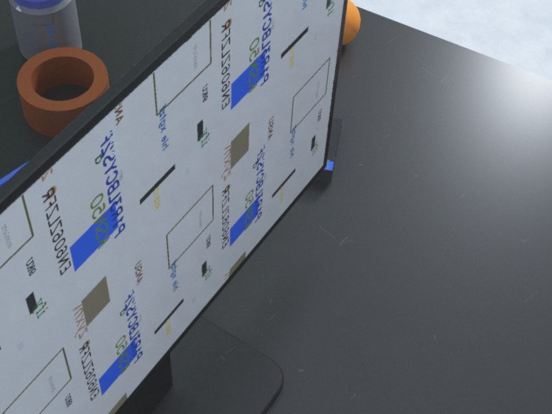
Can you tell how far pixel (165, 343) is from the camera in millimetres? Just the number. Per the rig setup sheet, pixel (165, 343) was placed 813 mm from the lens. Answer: 813
